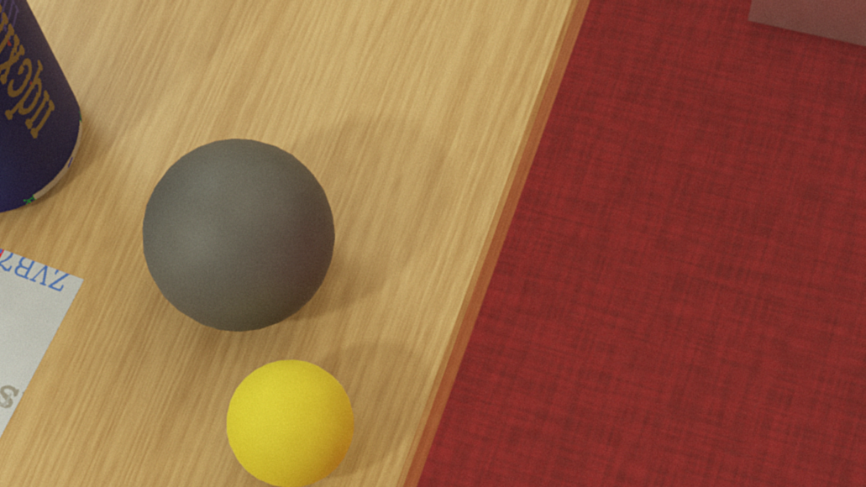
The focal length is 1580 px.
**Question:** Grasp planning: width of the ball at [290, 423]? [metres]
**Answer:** 0.041

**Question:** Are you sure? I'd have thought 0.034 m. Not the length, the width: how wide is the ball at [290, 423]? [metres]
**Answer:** 0.041

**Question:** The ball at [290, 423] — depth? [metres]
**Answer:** 0.509

